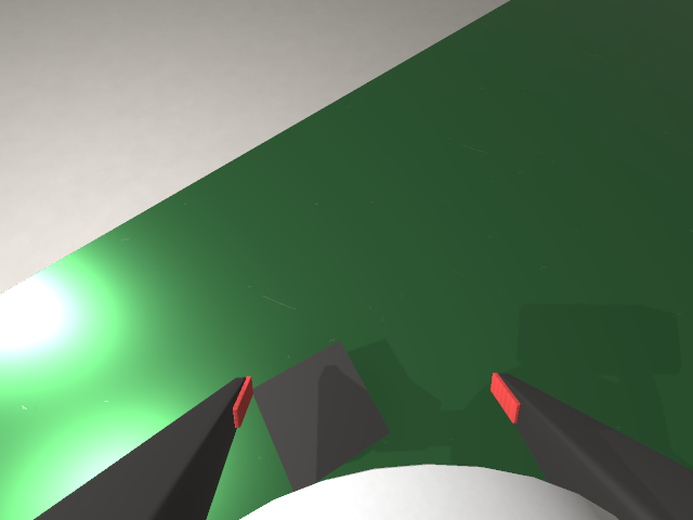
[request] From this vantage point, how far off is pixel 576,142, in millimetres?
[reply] 293 mm
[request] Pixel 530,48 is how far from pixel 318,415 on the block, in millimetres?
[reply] 417 mm
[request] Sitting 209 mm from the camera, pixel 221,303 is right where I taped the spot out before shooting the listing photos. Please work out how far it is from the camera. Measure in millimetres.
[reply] 209 mm
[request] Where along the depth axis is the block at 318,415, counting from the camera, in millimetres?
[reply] 144 mm
